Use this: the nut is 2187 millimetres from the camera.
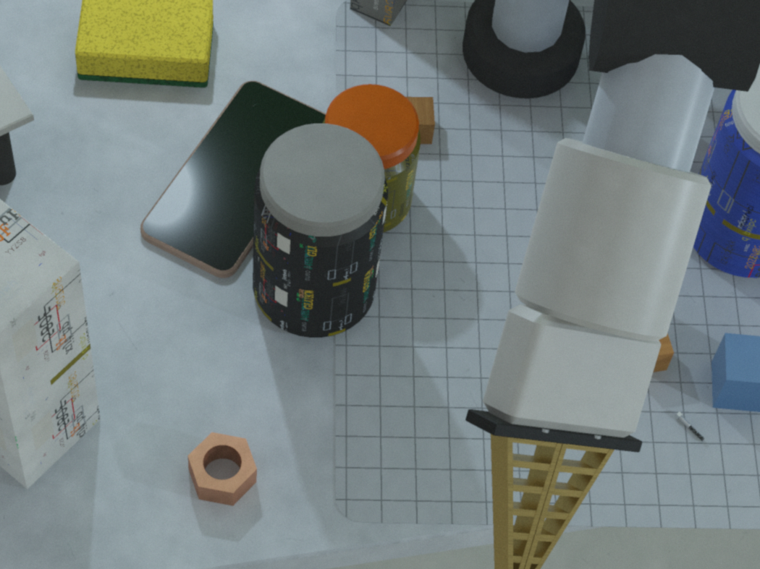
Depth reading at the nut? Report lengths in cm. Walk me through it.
Depth ≈ 218.7 cm (your figure)
No estimate is needed, so the answer is 218.7 cm.
